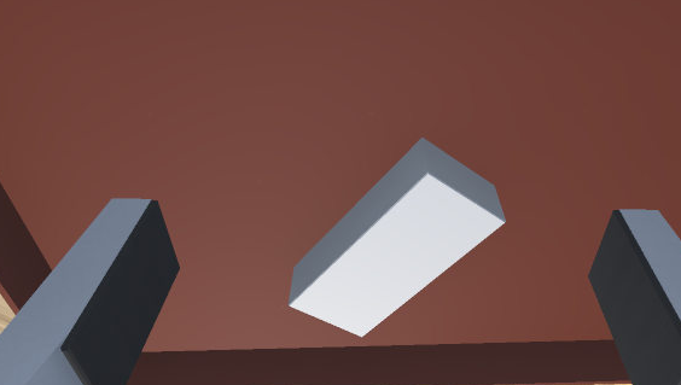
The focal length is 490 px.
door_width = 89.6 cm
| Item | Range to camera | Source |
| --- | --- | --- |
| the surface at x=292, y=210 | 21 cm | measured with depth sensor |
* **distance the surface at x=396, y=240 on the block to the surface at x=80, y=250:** 11.1 cm
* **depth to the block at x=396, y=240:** 18.8 cm
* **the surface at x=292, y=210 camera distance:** 21 cm
